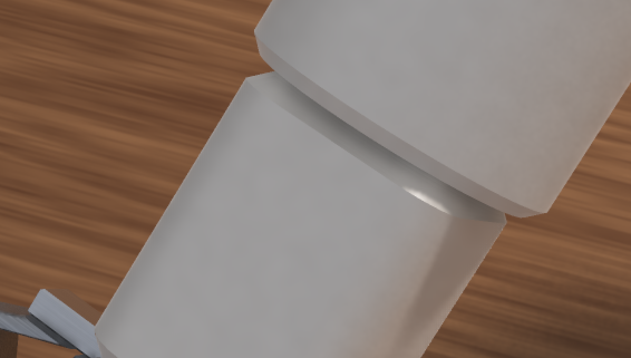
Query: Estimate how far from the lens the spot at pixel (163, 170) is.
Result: 61.5cm
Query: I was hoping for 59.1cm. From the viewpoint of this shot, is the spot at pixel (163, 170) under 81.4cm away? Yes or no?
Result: yes
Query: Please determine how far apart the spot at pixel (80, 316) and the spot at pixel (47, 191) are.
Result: 22.6cm
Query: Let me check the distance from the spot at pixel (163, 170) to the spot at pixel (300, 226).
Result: 27.1cm
